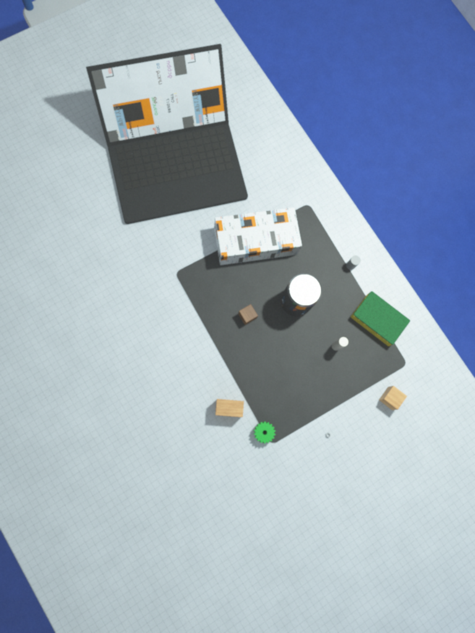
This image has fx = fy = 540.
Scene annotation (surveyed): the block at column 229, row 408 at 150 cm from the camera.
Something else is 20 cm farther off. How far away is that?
170 cm
